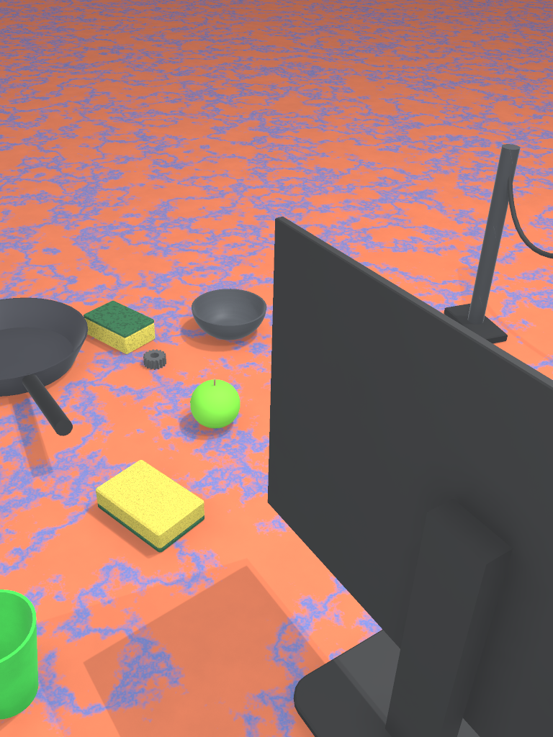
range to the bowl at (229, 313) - 1.27 m
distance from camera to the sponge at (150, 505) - 0.86 m
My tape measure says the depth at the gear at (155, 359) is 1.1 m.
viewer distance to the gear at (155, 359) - 1.1 m
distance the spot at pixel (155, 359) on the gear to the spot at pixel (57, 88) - 1.71 m
